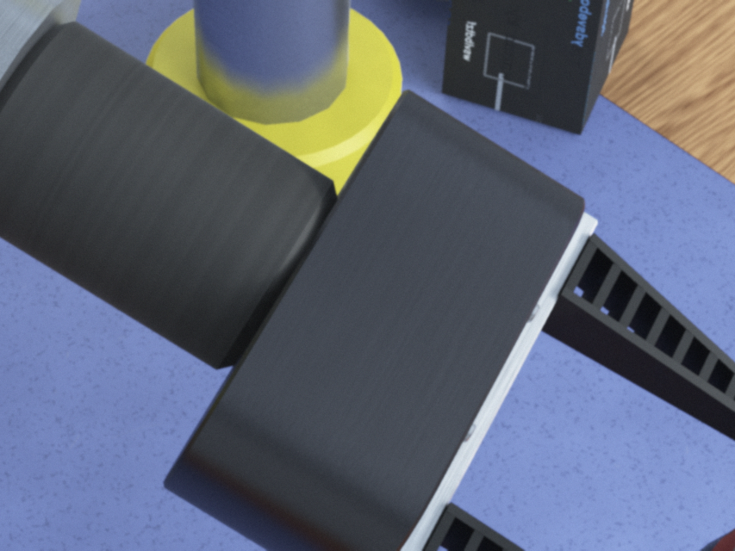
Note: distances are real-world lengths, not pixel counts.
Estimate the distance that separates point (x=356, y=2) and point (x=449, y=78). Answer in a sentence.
A straight line from point (x=356, y=2) to point (x=449, y=78) would be 7.5cm long.

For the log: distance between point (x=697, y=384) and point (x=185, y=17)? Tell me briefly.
Straight-line distance, point (x=697, y=384) to point (x=185, y=17): 44.3cm.

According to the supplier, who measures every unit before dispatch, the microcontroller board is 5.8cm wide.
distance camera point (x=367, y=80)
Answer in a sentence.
Measured from the camera, point (x=367, y=80) is 84.6cm away.

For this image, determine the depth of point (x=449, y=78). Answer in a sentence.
Point (x=449, y=78) has a depth from the camera of 88.1cm.

